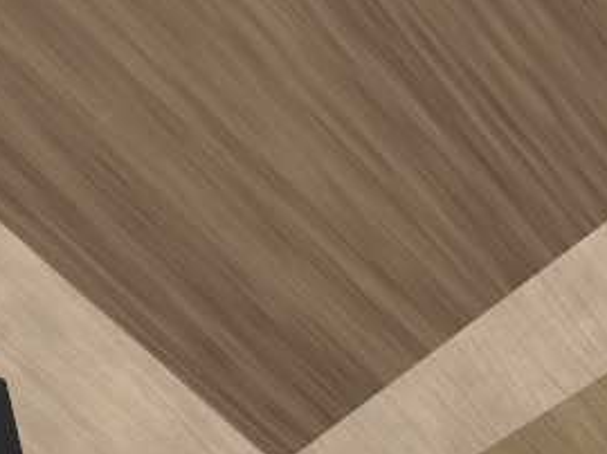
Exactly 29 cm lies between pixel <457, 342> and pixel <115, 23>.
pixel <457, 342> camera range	59 cm.
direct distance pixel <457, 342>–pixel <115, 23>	29 cm.
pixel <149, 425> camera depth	63 cm.
